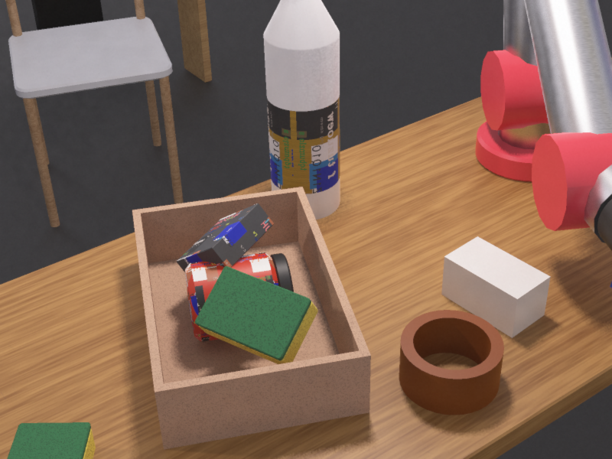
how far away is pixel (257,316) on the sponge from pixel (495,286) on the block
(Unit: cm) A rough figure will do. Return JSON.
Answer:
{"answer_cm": 26}
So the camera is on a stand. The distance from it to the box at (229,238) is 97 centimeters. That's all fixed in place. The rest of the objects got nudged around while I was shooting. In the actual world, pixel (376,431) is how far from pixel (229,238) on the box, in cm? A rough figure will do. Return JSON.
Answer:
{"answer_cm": 25}
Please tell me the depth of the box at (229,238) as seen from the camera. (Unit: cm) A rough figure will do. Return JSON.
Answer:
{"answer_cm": 97}
